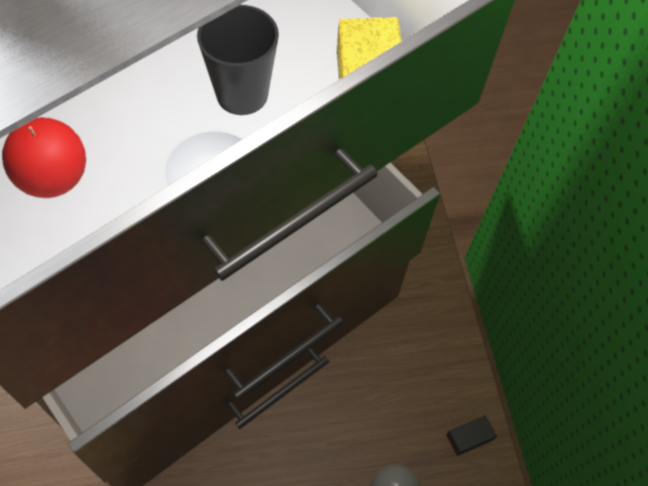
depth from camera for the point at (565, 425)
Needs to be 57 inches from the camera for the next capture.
Depth: 55.7 inches.
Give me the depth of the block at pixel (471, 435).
Depth: 40.8 inches.
